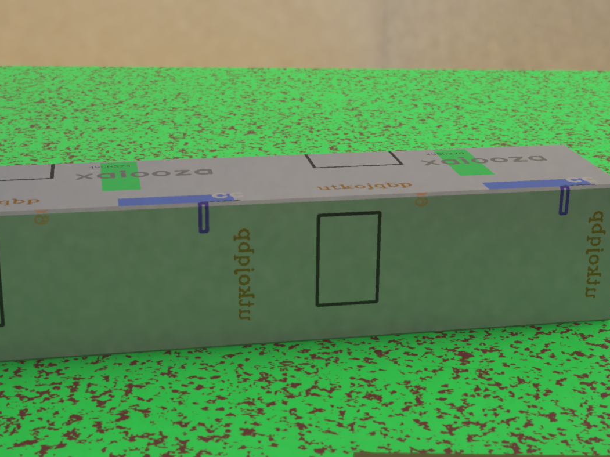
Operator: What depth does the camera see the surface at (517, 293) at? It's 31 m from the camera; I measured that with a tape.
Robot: It looks closer to 30.6 cm, so I'd double-check that 31 m.
